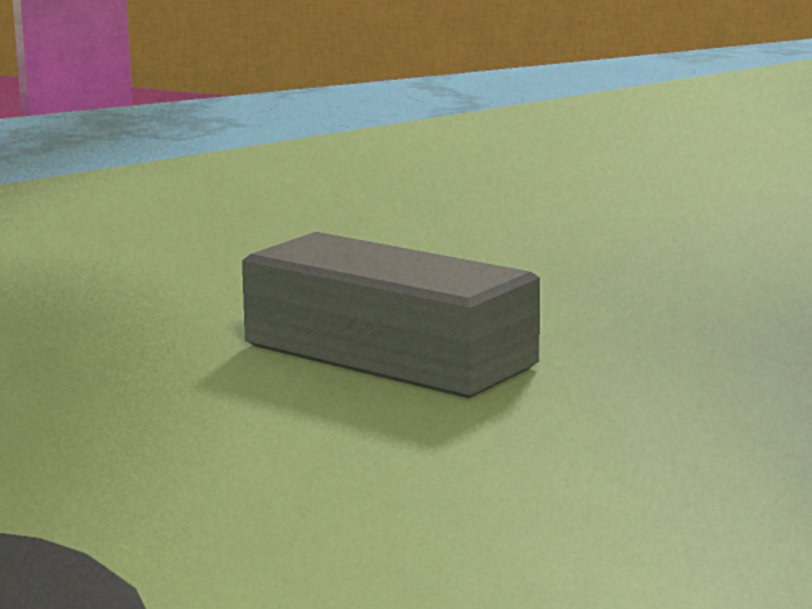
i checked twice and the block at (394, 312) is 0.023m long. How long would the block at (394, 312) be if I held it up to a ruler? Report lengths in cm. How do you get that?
True size = 2.3 cm (given)
So the length is 2.3 cm.
